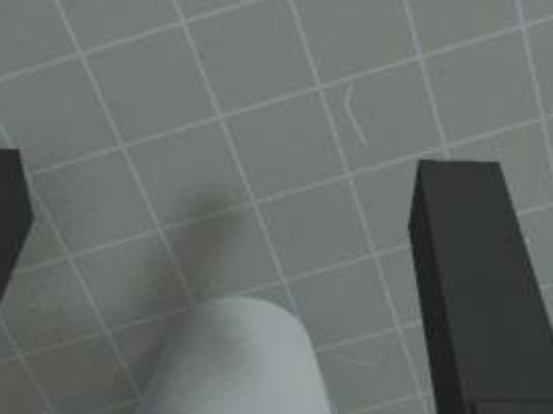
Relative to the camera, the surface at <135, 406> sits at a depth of 31 cm.
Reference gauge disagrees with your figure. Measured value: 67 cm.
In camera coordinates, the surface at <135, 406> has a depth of 67 cm.
